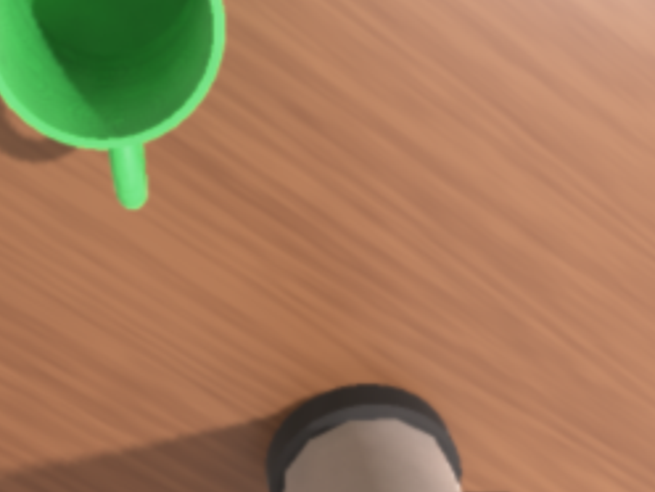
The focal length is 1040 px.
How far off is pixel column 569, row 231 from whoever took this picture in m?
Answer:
0.474
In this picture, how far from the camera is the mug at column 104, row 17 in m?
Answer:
0.392
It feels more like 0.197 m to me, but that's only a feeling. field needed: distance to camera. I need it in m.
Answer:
0.392
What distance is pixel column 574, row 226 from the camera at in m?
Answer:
0.473
